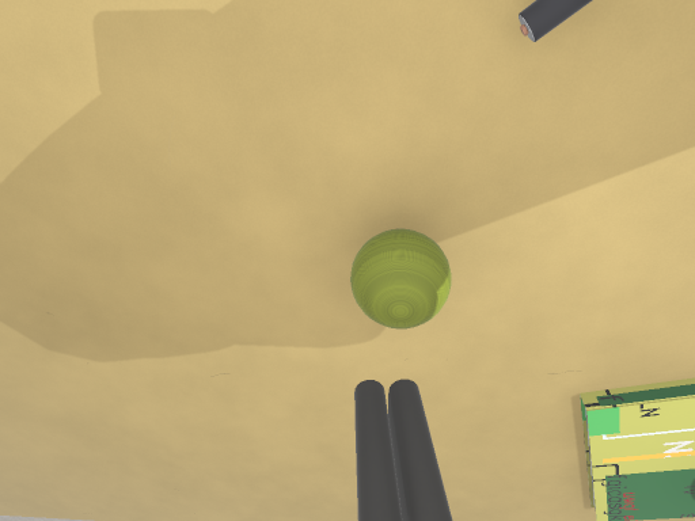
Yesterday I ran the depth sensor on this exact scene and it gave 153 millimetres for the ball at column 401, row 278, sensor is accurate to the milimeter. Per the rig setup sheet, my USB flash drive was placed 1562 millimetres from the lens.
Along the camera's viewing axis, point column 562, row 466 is 278 millimetres out.
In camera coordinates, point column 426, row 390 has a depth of 247 millimetres.
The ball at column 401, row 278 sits 153 millimetres from the camera.
